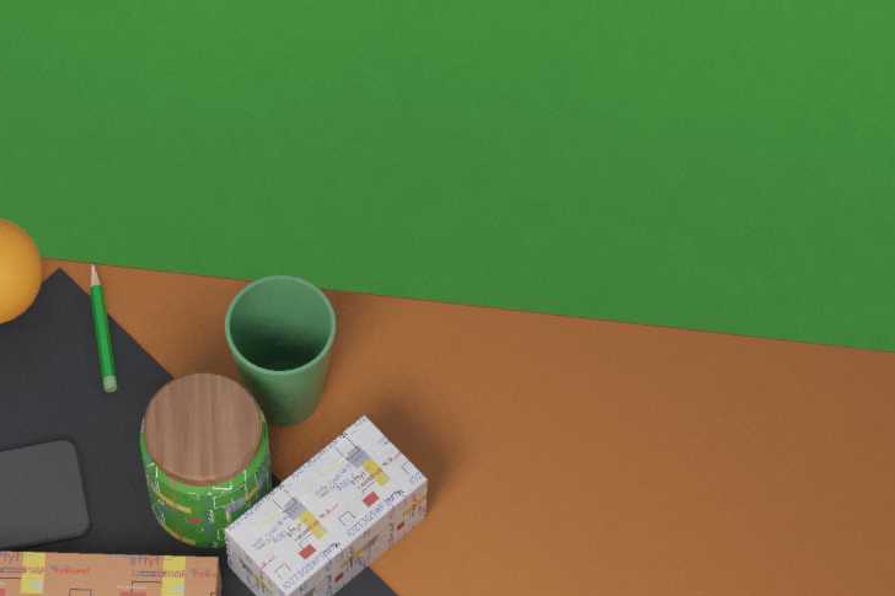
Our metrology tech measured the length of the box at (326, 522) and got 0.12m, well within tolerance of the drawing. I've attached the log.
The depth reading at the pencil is 1.83m.
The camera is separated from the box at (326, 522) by 1.72m.
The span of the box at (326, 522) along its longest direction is 0.12m.
